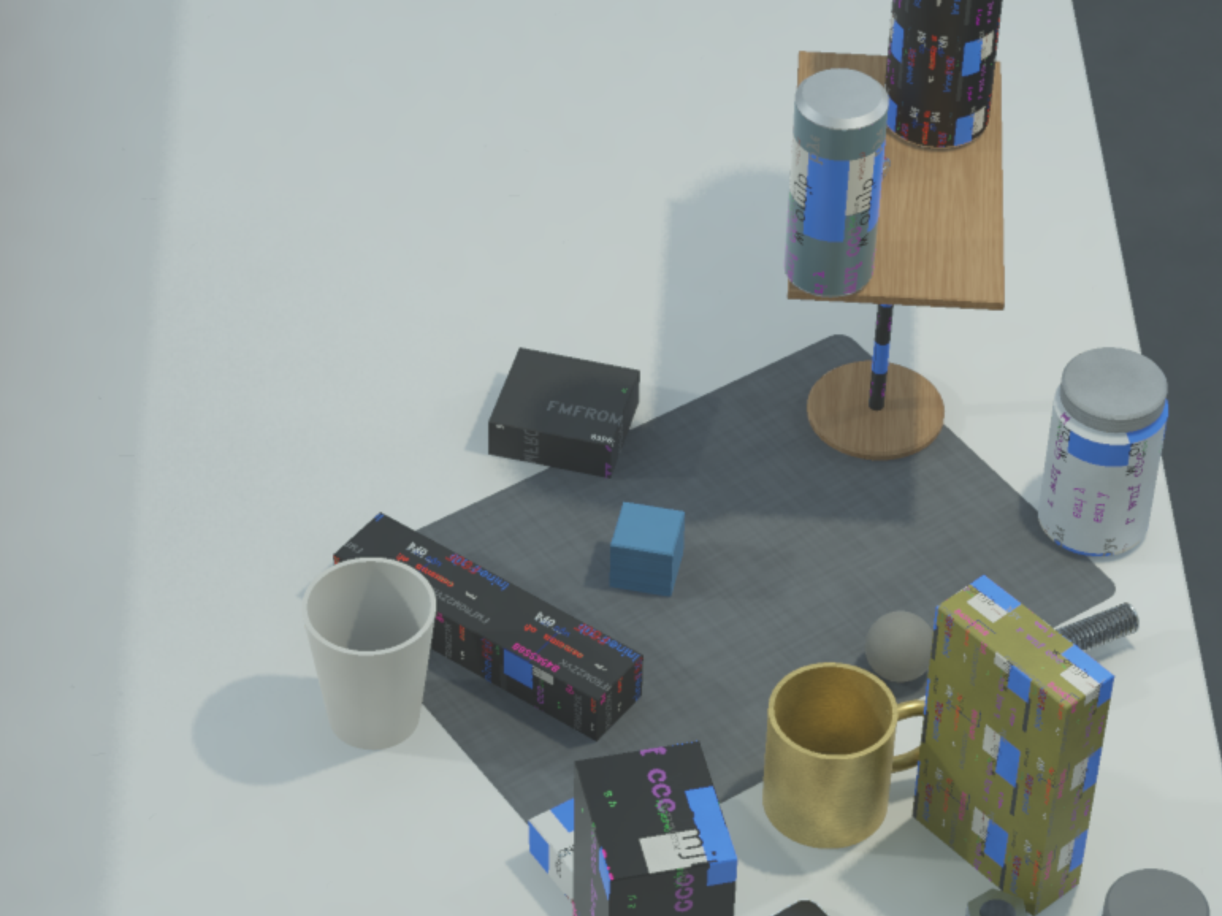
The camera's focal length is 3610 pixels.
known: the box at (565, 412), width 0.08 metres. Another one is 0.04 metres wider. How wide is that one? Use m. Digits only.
0.12
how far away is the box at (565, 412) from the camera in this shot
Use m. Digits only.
2.12
